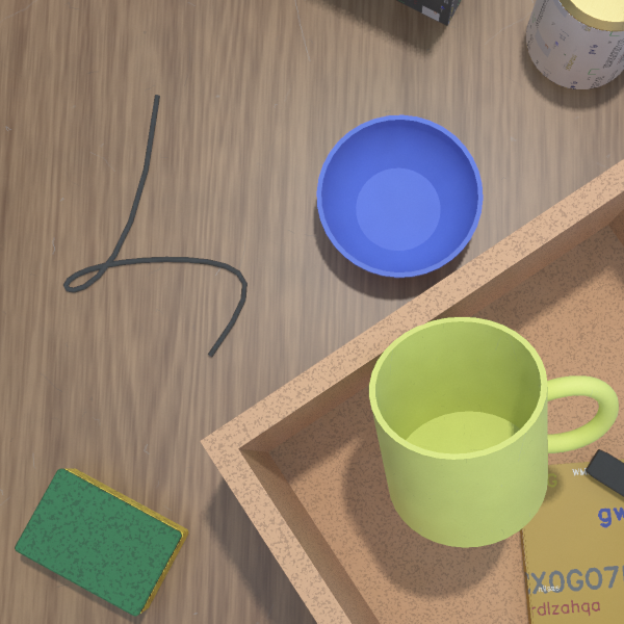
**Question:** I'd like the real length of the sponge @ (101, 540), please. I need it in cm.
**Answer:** 9 cm

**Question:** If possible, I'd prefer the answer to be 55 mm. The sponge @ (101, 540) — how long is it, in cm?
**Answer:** 9 cm

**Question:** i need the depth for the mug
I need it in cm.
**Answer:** 60.9 cm

